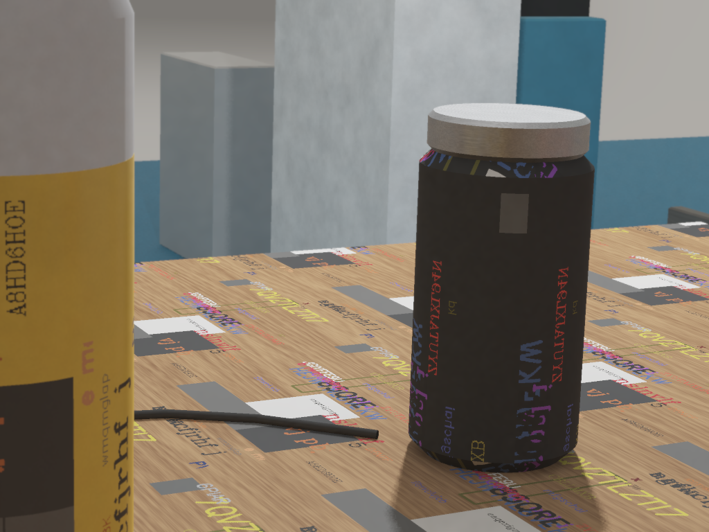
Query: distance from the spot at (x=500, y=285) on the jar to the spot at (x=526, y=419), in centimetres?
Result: 5.4 cm.
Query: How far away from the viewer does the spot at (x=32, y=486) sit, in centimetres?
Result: 40.7 cm.
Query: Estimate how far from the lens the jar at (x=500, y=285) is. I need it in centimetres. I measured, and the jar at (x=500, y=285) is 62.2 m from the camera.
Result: Roughly 62.2 cm. The 62.2 m figure must have the wrong number or unit.
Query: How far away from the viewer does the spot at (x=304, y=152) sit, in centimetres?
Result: 262.6 cm.
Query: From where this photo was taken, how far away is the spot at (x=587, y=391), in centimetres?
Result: 75.7 cm.
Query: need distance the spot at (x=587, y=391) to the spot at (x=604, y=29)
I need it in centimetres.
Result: 219.2 cm.
